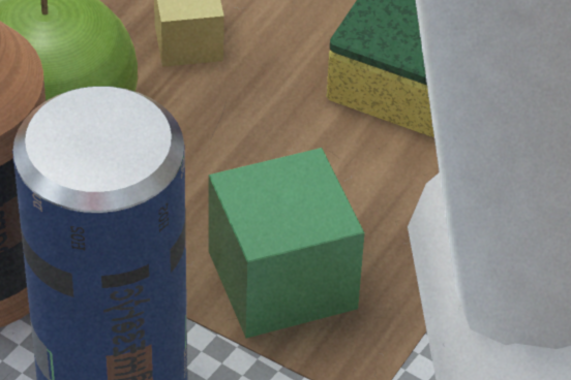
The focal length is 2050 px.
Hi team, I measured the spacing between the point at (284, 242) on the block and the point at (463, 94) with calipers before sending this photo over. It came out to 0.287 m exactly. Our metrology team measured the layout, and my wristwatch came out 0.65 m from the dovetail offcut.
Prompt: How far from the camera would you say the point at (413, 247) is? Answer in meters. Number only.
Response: 0.56

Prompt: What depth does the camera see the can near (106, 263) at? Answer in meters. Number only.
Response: 0.636

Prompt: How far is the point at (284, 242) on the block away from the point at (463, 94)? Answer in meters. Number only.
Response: 0.287

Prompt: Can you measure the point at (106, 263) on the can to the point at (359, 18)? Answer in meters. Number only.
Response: 0.219

